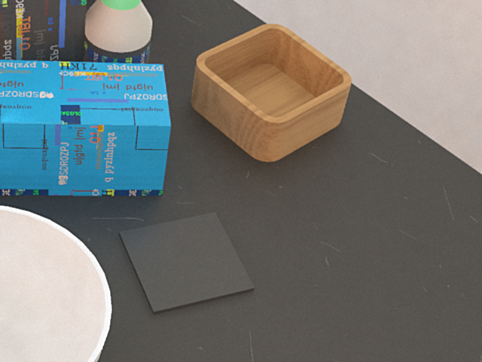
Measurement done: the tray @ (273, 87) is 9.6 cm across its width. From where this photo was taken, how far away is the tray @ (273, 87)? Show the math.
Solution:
Real size: about 9.6 cm (given)
Edges: (217, 46), (323, 133)
Size in the image = sqrt((323 - 217)^2 + (133 - 46)^2) = 137 px
Focal length: about 1050 px
Distance = focal length * real size / size in the image = 1050 * 9.6 / 137 = 73.6 cm
